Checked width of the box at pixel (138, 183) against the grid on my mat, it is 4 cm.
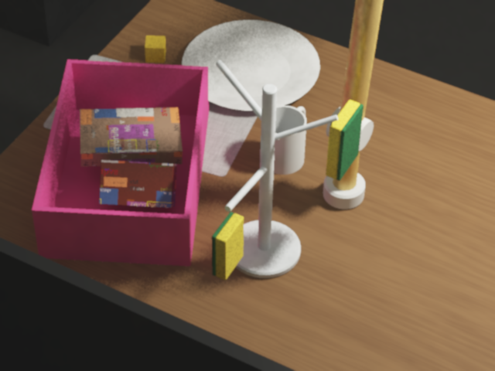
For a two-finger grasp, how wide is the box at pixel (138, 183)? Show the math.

Real size = 4.0 cm, as given
No estimate is needed, so the answer is 4.0 cm.
